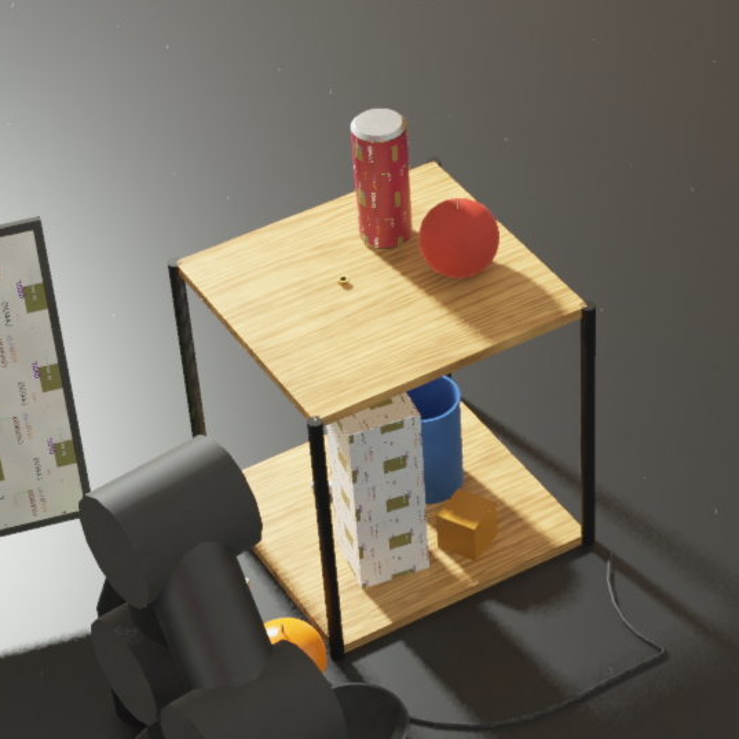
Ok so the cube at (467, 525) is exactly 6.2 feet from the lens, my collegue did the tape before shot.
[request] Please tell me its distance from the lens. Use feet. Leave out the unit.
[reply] 6.2
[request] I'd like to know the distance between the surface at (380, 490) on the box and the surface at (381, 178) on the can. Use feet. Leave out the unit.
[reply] 0.8
